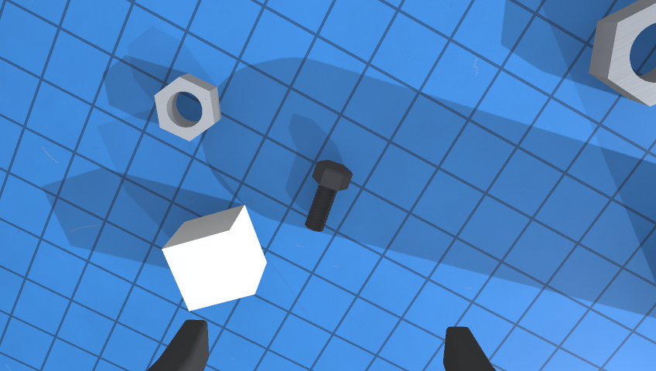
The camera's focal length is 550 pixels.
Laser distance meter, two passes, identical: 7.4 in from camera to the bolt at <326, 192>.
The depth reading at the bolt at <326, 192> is 7.4 in.
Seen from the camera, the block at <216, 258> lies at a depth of 7.1 in.
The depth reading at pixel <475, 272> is 8 in.
